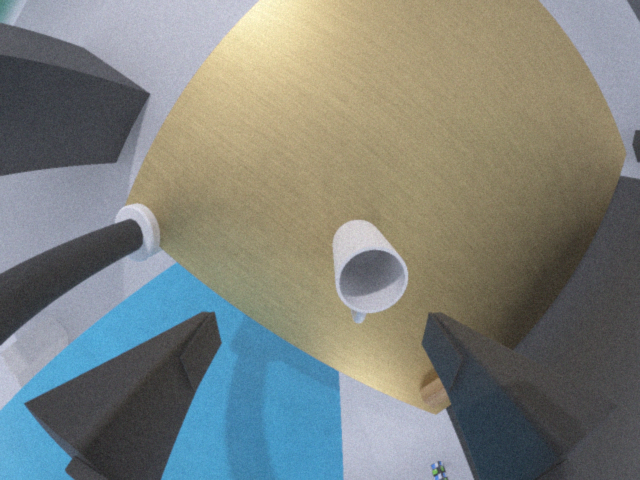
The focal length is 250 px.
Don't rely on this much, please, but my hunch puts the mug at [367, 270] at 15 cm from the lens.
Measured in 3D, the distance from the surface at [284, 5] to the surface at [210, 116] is 19 cm.
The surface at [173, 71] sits 76 cm from the camera.
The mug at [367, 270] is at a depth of 31 cm.
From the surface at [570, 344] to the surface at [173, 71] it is 157 cm.
